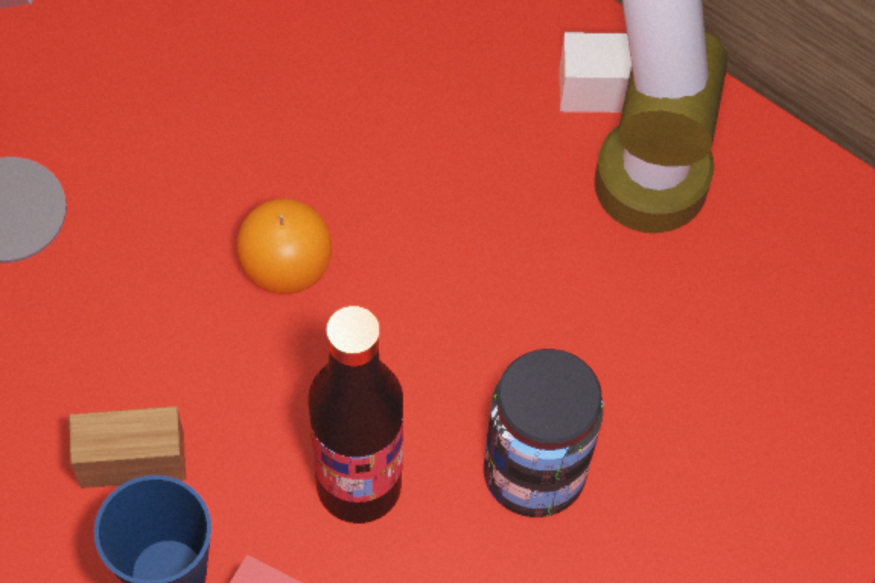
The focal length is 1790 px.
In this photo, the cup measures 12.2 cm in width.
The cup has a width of 12.2 cm.
